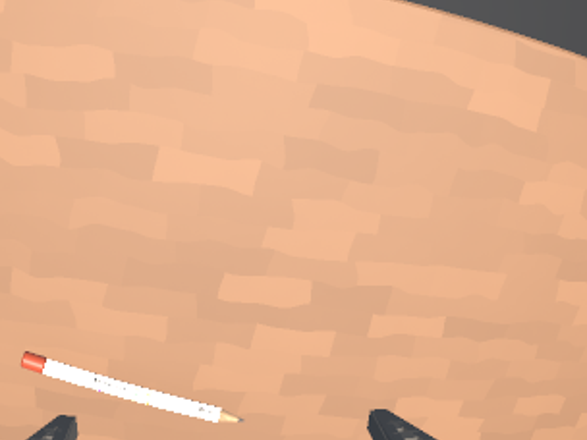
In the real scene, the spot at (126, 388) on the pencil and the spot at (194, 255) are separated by 3.2 inches, point to point.
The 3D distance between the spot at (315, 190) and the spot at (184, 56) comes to 3.5 inches.
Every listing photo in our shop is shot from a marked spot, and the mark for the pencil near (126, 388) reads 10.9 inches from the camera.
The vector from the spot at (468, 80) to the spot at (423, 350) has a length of 5.9 inches.
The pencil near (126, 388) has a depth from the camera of 10.9 inches.
